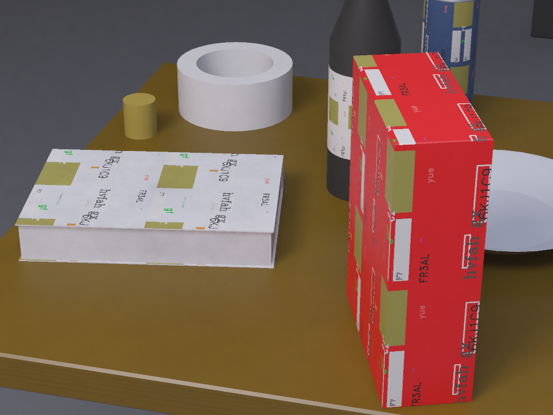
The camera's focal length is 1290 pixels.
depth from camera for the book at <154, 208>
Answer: about 103.2 centimeters
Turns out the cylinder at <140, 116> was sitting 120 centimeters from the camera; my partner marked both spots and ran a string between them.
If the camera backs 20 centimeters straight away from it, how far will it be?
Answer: 140 centimeters
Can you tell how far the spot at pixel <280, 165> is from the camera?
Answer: about 108.9 centimeters
